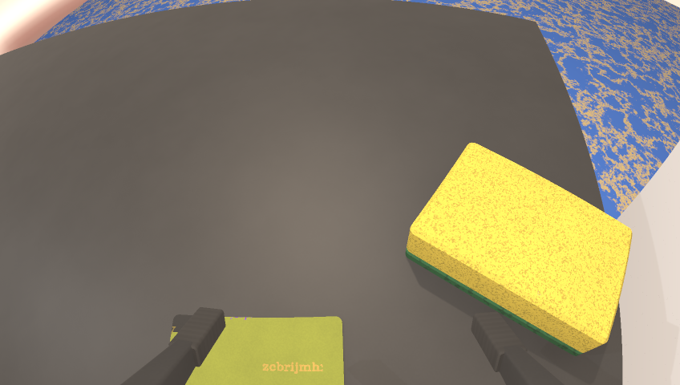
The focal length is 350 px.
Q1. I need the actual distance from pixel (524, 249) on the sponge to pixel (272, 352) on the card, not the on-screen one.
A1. Around 12.2 cm.

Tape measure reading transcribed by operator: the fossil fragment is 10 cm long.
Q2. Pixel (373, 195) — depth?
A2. Around 19.2 cm.

